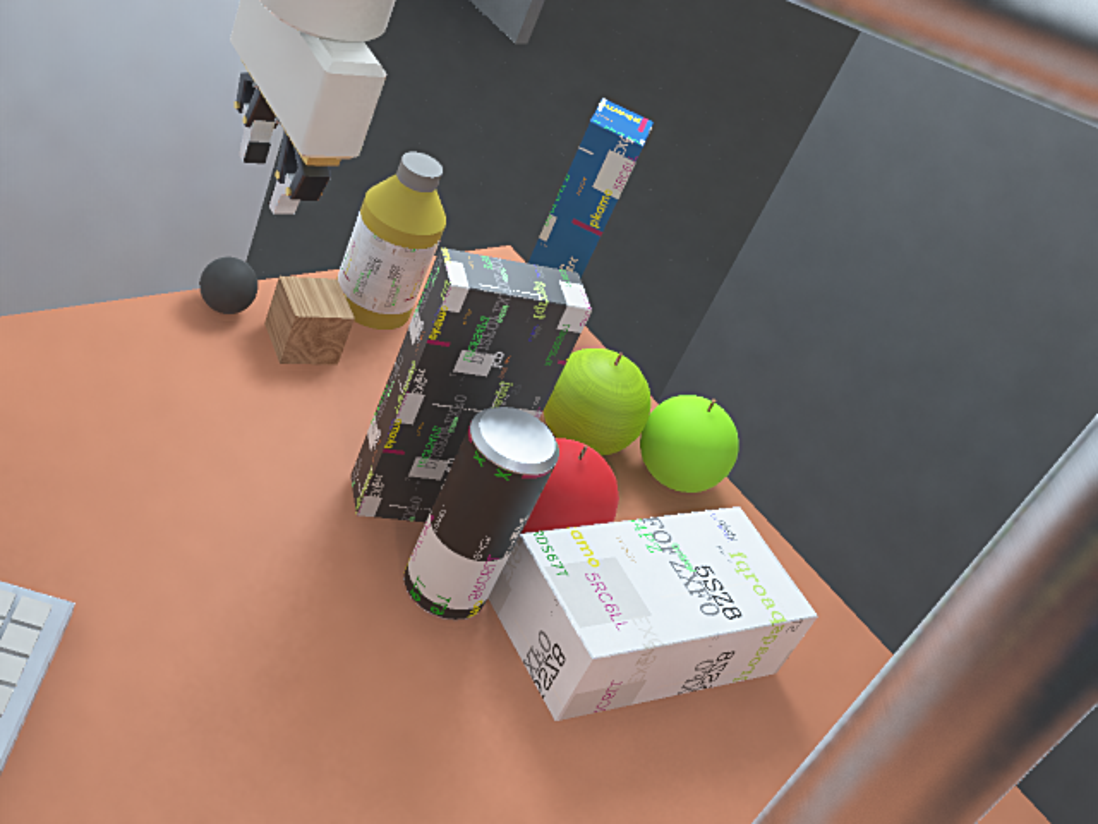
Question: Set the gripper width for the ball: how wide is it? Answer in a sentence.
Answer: For the ball, the width is 3.8 cm.

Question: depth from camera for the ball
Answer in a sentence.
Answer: The ball has a depth from the camera of 97.2 cm.

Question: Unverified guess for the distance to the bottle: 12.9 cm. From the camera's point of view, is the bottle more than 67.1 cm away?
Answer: Yes.

